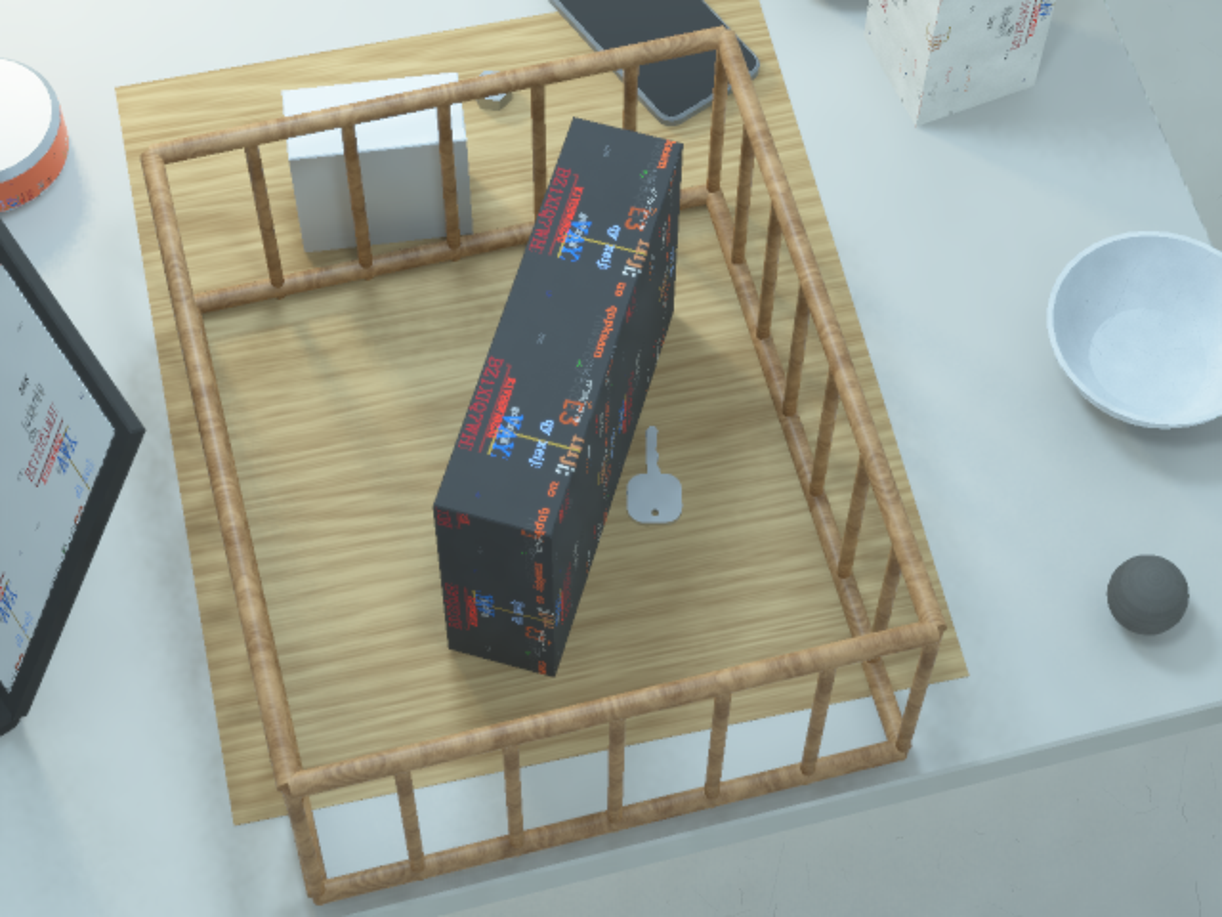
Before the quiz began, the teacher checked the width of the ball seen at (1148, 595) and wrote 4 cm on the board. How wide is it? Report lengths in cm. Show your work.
True size = 4.0 cm (your figure)
So the width is 4.0 cm.
